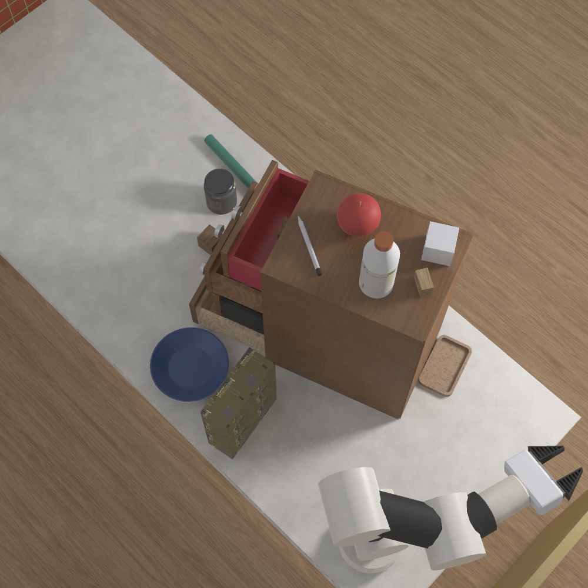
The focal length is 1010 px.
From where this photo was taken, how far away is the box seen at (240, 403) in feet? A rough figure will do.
6 ft.

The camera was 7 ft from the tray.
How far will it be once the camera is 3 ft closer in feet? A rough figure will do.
4 ft.

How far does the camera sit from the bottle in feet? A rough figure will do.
5 ft.

